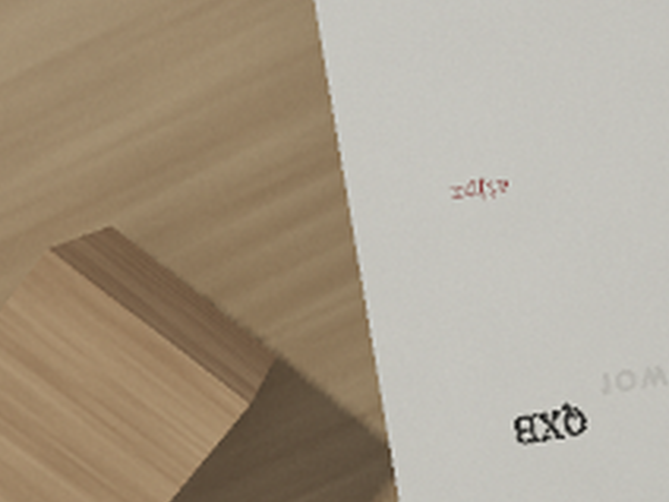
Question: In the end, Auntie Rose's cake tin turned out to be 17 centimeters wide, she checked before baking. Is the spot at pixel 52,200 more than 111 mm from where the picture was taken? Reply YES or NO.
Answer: YES.

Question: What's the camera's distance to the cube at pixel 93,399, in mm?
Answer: 130 mm.

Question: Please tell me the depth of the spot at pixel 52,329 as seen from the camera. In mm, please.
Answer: 129 mm.

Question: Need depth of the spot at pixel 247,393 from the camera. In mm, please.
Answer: 132 mm.

